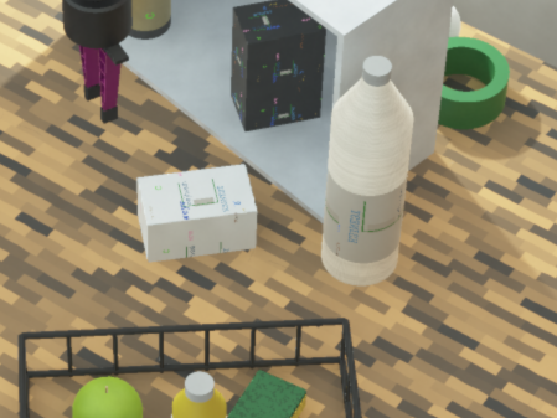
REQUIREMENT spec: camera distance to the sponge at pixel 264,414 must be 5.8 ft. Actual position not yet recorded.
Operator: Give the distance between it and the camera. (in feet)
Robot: It's roughly 8 ft from the lens.
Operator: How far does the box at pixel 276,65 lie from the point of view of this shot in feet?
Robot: The box at pixel 276,65 sits about 8.7 ft away.
